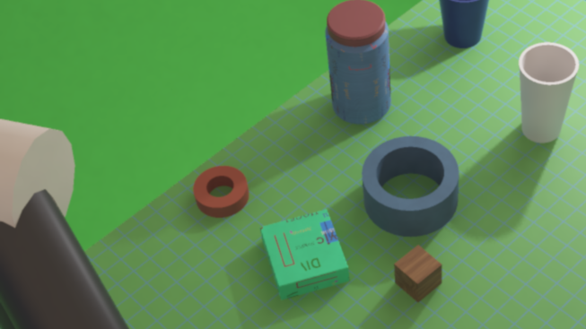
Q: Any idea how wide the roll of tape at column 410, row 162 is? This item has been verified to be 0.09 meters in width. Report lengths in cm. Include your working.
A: Actual size ≈ 9.0 cm (from the question)
Answer: 9.0 cm
